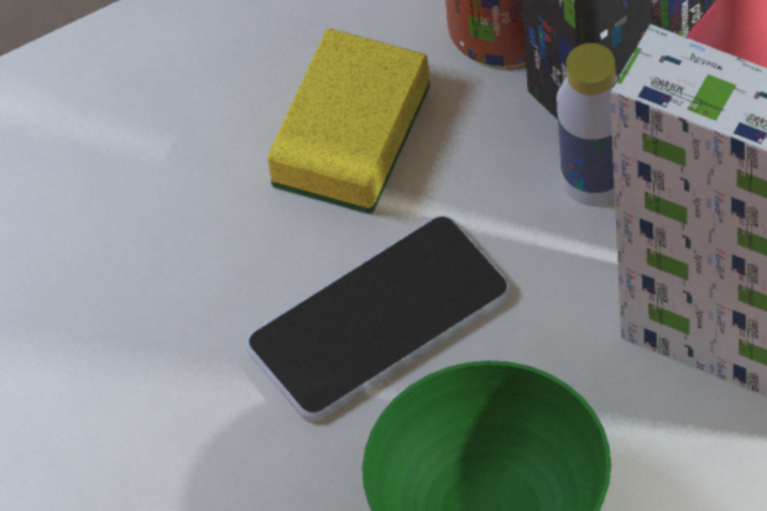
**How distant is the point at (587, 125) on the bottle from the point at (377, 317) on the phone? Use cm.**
18 cm

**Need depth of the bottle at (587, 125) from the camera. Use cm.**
315 cm

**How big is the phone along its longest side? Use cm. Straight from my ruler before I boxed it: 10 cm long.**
10 cm

